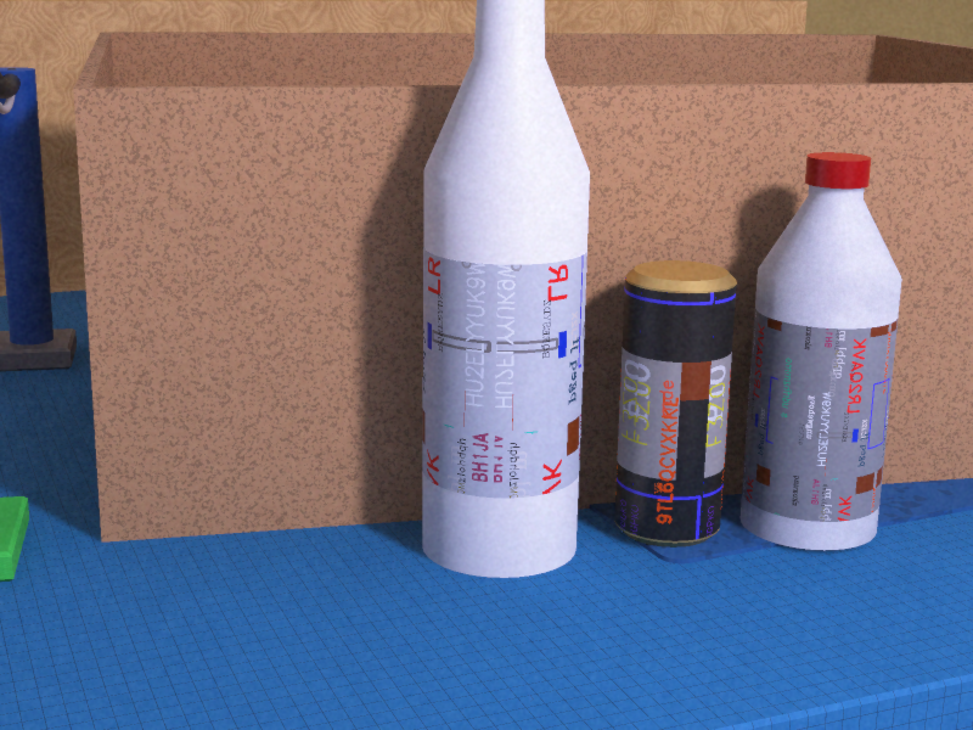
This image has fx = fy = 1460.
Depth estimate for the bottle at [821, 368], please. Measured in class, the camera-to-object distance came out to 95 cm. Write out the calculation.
Depth ≈ 95.0 cm (from the question)
There's nothing to calculate: the depth is 95.0 cm.
